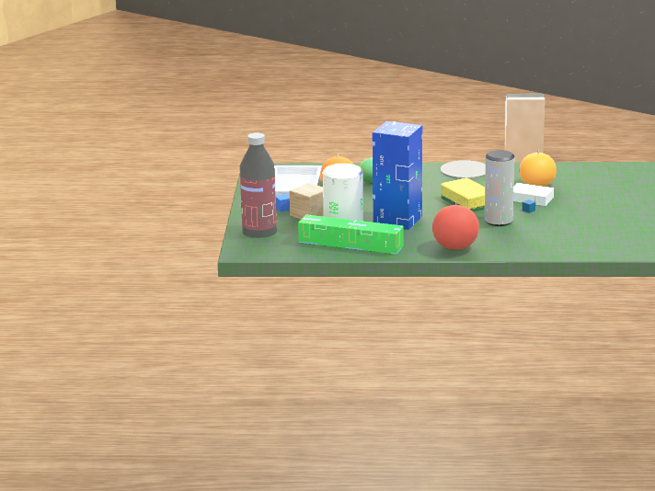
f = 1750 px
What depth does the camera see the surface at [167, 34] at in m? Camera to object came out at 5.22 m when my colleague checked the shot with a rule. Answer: 5.22
